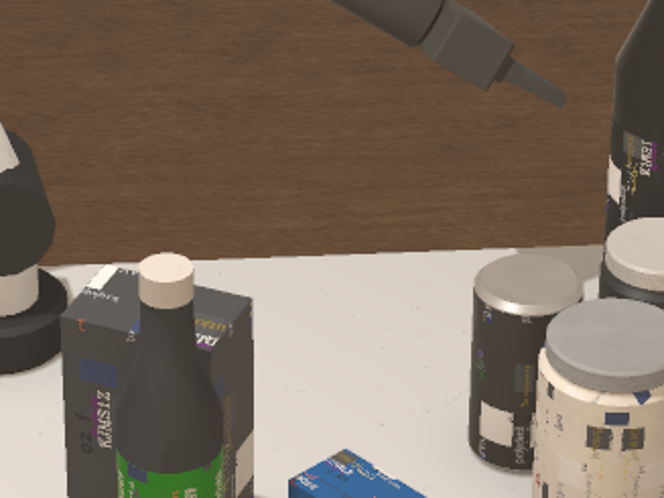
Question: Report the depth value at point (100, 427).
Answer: 194 cm

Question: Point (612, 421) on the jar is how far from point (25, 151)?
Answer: 43 cm

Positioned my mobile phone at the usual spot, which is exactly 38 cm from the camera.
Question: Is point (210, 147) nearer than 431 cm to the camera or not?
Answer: Yes

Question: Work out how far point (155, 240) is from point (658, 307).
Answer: 146 cm

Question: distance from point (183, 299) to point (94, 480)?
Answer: 19 cm

